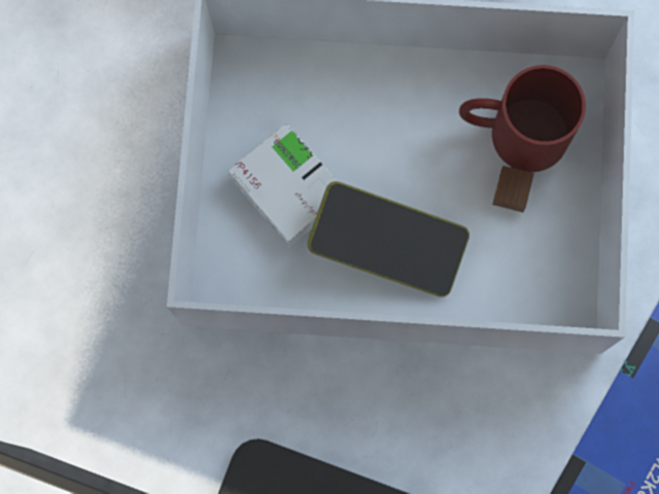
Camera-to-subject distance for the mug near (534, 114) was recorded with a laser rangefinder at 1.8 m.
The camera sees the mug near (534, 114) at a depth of 1.8 m.
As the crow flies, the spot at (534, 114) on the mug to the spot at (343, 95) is 0.25 m.
